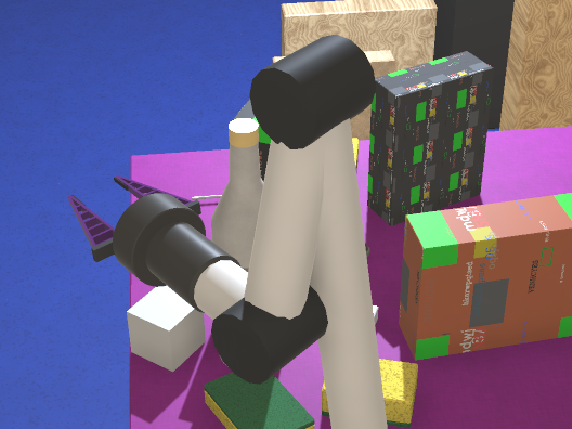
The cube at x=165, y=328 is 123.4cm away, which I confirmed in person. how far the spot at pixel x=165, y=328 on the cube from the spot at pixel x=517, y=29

208cm

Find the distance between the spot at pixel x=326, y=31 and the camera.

341.2cm

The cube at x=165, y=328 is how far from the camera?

123.4cm

